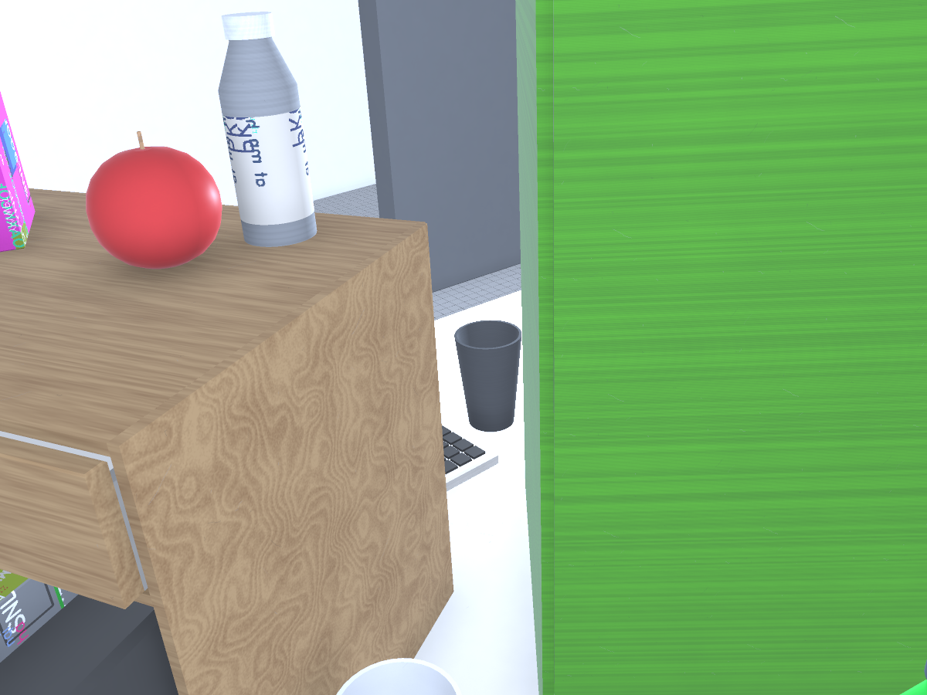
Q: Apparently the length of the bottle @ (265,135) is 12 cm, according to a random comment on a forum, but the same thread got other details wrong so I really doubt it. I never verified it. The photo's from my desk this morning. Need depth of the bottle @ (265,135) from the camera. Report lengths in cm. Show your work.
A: True size ~ 14.1 cm
Opposite edges: (245, 12), (283, 245)
Size in the image = sqrt((283 - 245)**2 + (245 - 12)**2) = 236 px
Focal length ~ 830 px
Depth = focal length * true size / size in the image = 830 * 14.1 / 236 = 49.6 cm
